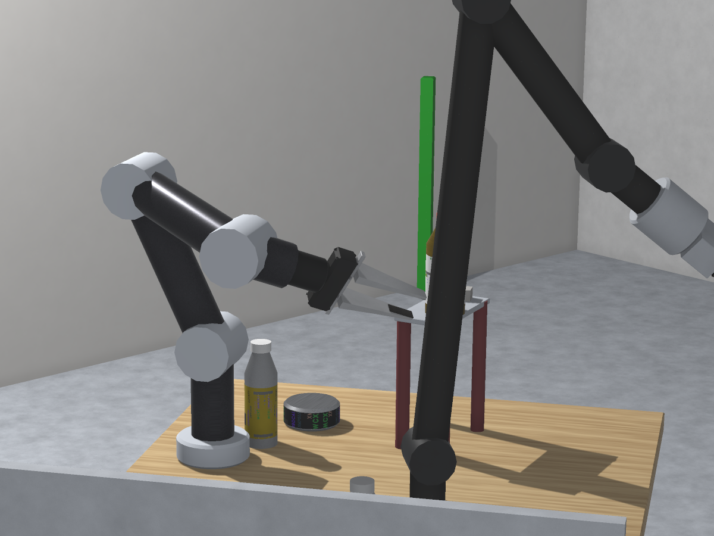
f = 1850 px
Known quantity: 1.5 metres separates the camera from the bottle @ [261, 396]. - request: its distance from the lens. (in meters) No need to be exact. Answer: 1.5 metres
